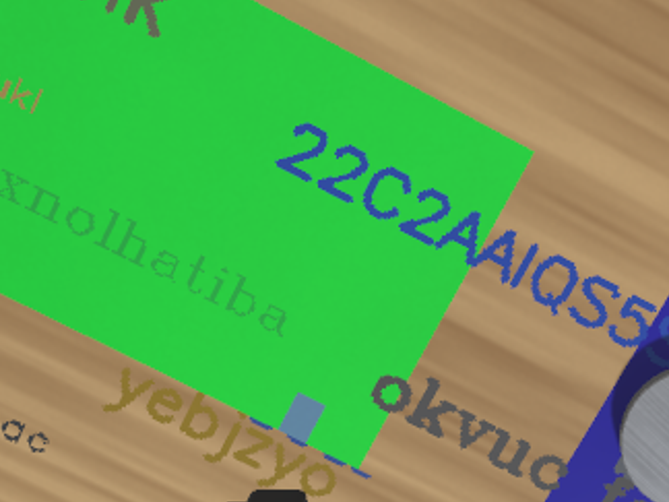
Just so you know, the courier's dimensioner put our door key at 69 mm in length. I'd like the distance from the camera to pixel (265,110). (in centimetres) Approximately 15.1 cm.
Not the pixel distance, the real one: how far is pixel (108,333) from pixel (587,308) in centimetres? 6.1 cm
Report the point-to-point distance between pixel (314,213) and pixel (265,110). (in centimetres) Roughly 1.4 cm in a straight line.
